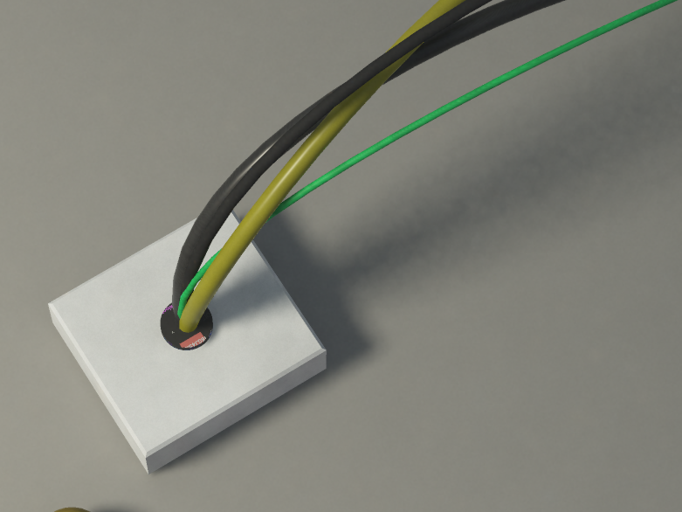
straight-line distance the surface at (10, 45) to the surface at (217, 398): 0.27 metres
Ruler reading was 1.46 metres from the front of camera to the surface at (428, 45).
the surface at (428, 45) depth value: 1.46 metres
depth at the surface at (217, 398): 1.55 metres
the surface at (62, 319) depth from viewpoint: 1.57 metres
